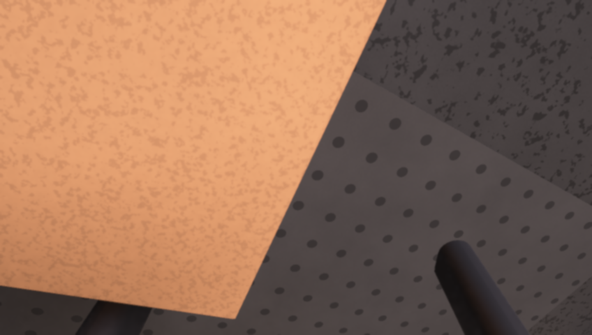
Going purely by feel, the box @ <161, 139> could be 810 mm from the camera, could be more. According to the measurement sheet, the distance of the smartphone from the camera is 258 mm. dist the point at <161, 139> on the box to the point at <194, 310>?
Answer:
Just about 39 mm.
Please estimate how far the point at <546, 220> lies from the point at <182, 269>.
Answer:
About 225 mm apart.
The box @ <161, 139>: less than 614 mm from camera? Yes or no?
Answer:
Yes.
